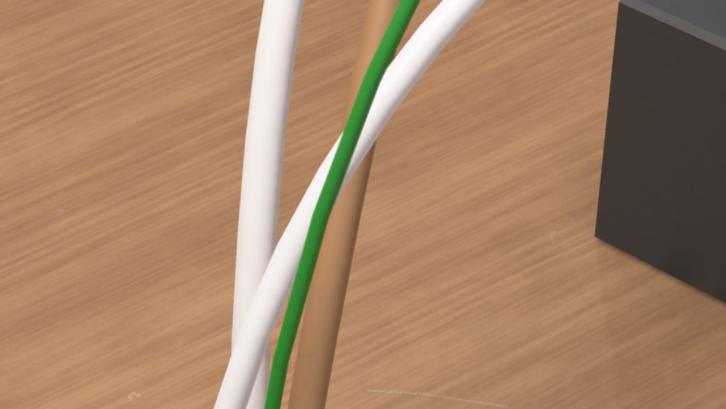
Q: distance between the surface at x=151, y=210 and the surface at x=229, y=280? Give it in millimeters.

40

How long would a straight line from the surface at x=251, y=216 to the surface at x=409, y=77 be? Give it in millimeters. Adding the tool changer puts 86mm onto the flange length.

53

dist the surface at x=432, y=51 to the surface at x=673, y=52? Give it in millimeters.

186

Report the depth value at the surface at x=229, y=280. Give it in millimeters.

693

